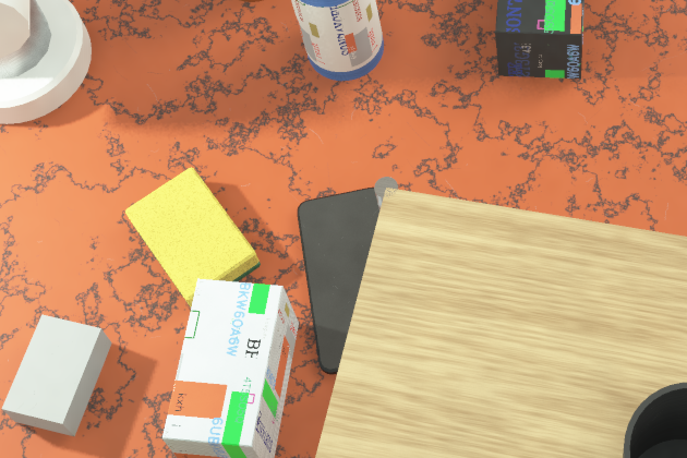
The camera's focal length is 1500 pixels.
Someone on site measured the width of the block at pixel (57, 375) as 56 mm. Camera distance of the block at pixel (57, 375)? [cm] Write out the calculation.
True span ≈ 5.6 cm, as given
Edge pixels: (22, 360), (93, 389)
Span in the image = √((93 − 22)² + (389 − 360)²) = 77 px
Depth = focal length × true span ÷ span in the image = 1500 × 5.6 ÷ 77 = 109.1 cm
